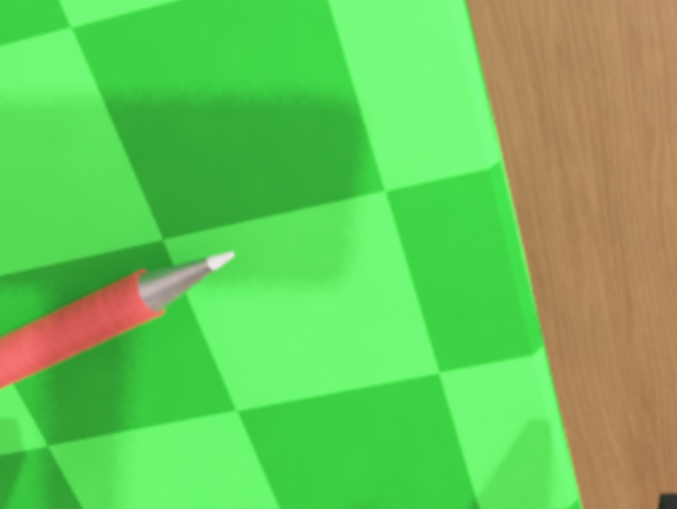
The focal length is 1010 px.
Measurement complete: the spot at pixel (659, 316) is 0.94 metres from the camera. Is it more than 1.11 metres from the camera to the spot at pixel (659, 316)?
no

